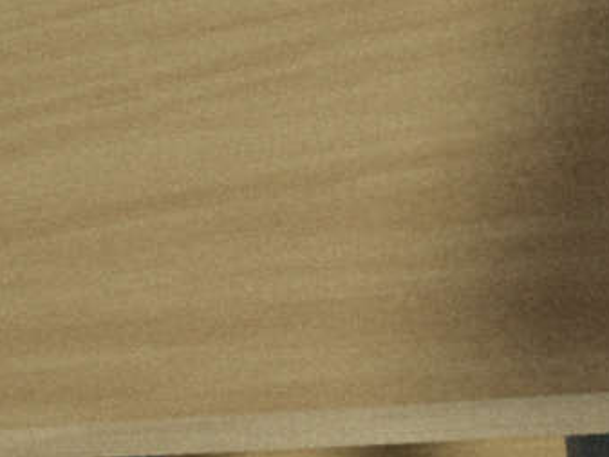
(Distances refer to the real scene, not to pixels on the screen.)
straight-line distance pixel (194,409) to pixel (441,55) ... 1.2 inches
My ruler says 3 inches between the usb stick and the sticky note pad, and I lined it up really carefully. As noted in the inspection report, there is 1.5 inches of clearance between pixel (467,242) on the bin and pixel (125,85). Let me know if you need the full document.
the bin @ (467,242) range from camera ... 2.1 inches
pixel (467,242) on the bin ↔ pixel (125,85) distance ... 1.5 inches
